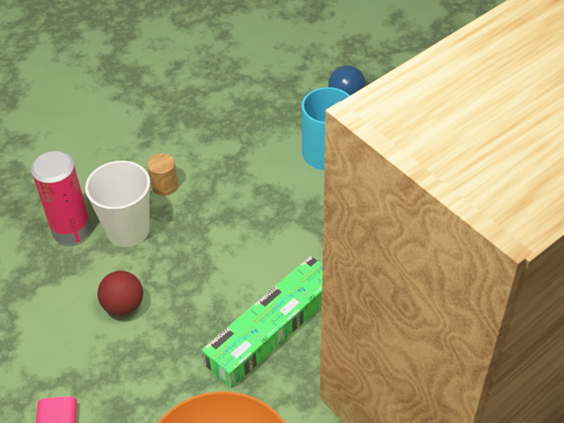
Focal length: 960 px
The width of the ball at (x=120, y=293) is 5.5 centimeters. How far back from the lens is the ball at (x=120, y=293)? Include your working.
Physical size ≈ 5.5 cm (your figure)
Endpoints: (97, 293), (142, 293)
Size in pixels = 142 − 97 = 45 px
Distance from the camera = focal length × physical size ÷ size in pixels = 960 × 5.5 ÷ 45 = 117.3 cm
